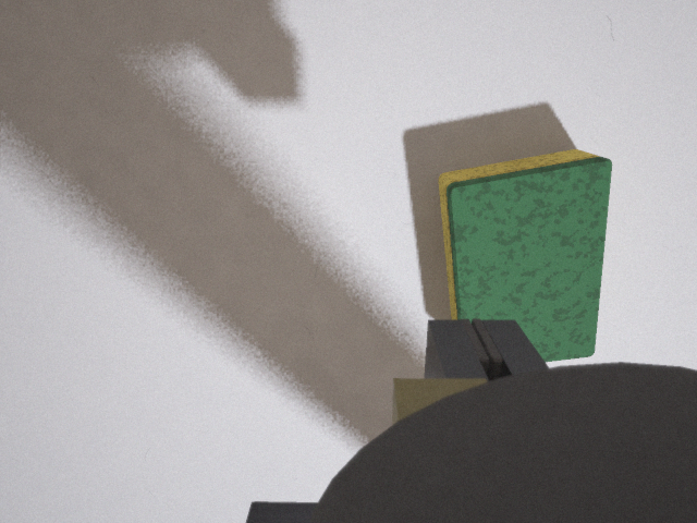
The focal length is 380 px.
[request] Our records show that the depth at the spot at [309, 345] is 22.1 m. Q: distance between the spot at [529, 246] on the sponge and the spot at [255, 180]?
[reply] 12.8 cm.
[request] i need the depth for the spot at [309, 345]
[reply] Roughly 22.1 cm. The 22.1 m figure must have the wrong number or unit.
